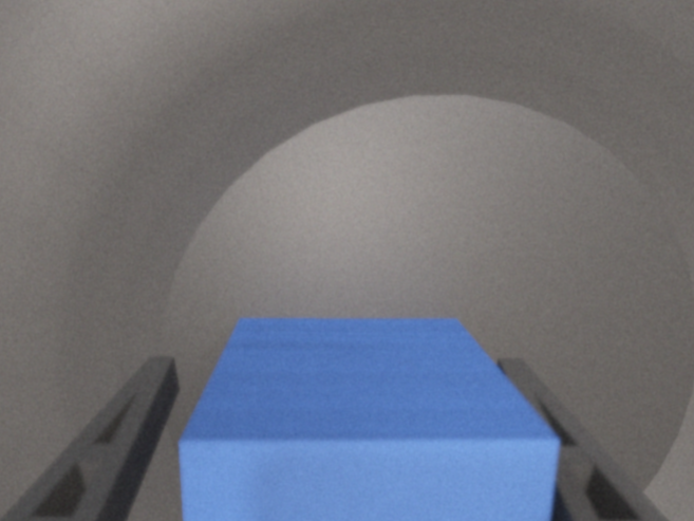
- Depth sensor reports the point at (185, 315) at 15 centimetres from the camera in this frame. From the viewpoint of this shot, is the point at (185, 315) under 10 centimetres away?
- no
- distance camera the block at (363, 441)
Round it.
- 9 centimetres
